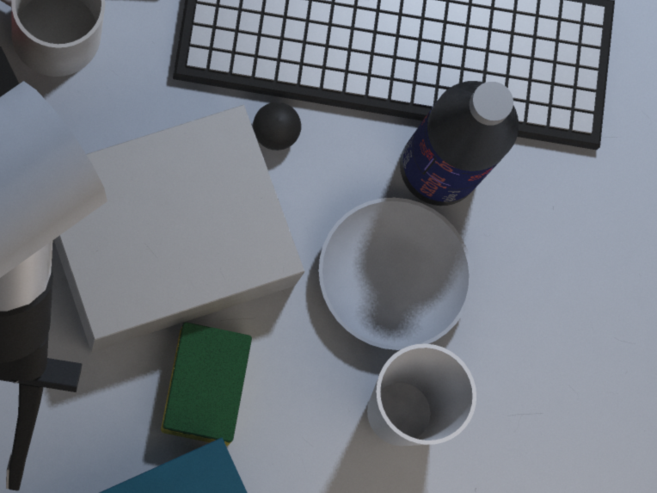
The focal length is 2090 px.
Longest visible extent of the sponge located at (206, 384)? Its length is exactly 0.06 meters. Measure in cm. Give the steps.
True size ~ 6.0 cm (given)
There's nothing to calculate: the length is 6.0 cm.
